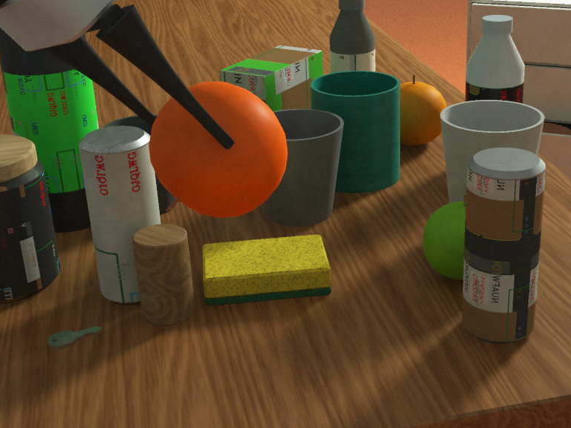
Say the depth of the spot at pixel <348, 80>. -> It's 96 centimeters away.
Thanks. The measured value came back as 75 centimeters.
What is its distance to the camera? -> That's given as 75 centimeters.
